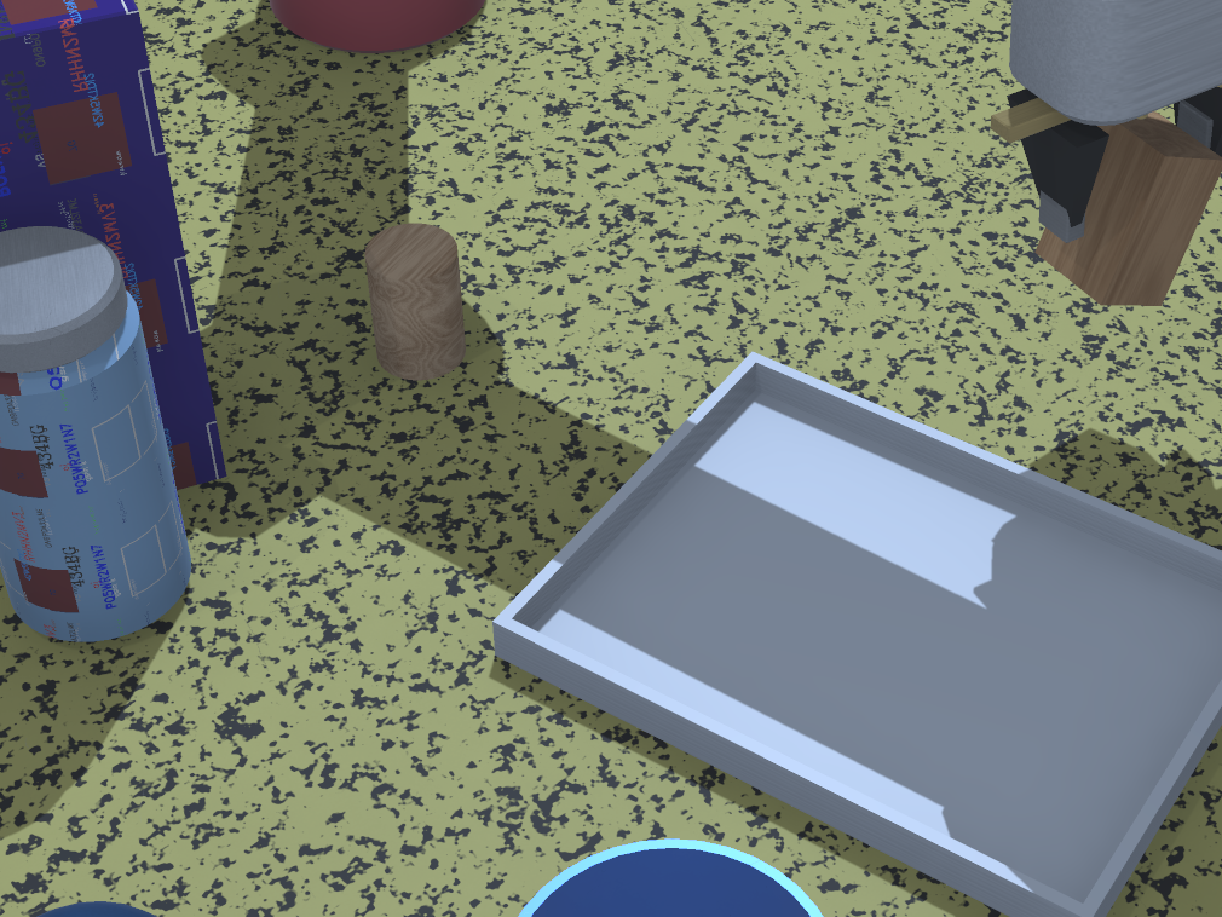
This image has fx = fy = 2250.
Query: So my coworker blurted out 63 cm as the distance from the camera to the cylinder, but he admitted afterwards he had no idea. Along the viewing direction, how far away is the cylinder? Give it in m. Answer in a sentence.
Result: Along the camera's viewing axis, the cylinder is 0.828 meters out.
